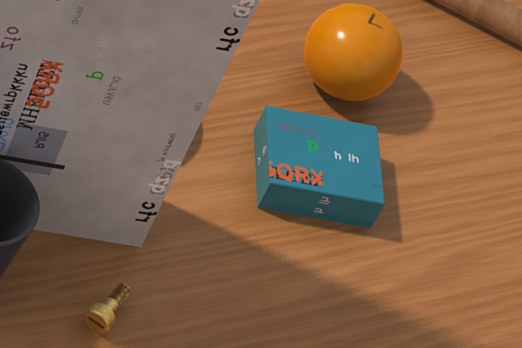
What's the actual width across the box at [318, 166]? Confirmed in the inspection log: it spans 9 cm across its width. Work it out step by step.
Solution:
True size ≈ 9.0 cm (as stated)
There's nothing to calculate: the width is 9.0 cm.
